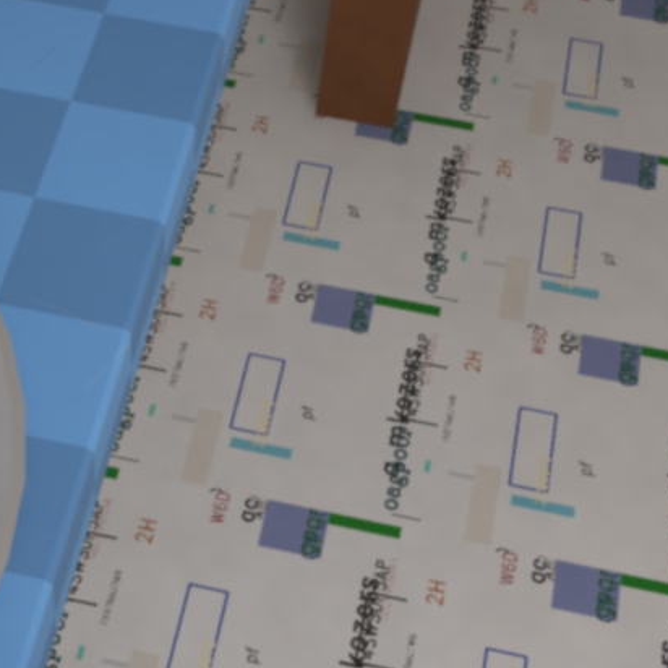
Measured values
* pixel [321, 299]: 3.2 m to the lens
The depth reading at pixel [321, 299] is 3.2 m.
